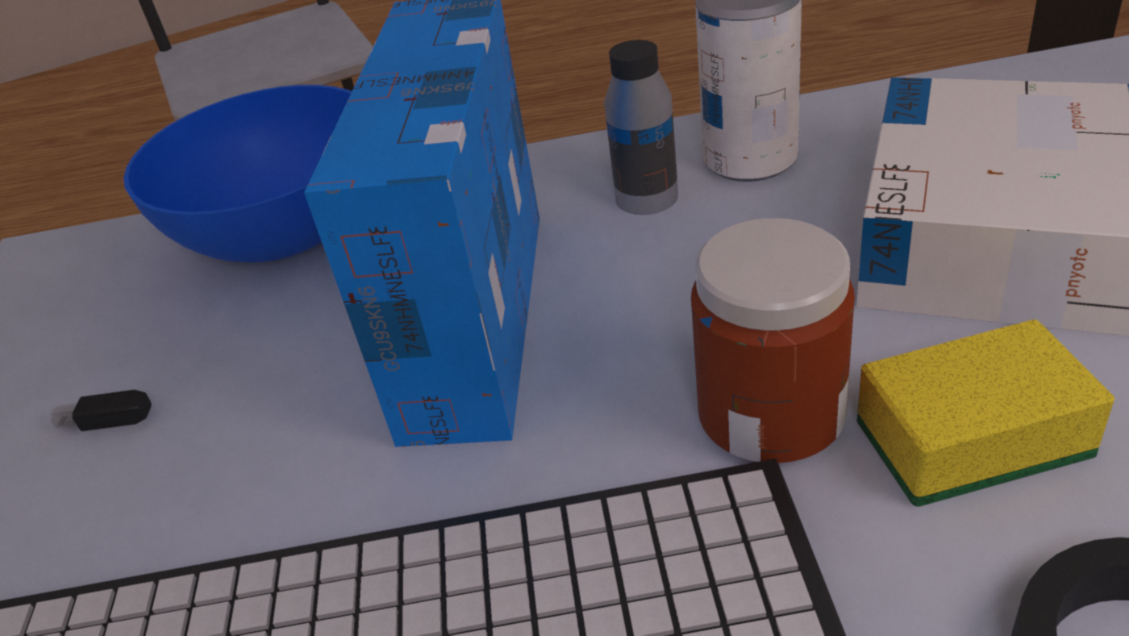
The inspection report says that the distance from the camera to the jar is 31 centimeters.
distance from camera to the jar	31 centimeters.
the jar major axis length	8 centimeters.
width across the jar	5 centimeters.
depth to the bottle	45 centimeters.
